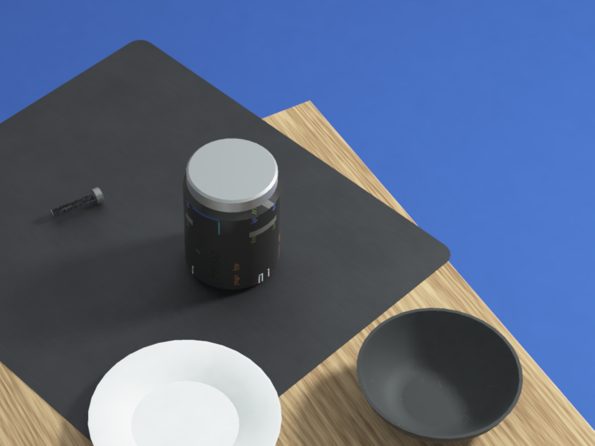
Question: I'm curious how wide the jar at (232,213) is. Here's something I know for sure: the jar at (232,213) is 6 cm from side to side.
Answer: 6 cm

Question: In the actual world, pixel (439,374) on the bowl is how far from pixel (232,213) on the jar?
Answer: 16 cm

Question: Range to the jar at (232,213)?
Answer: 101 cm

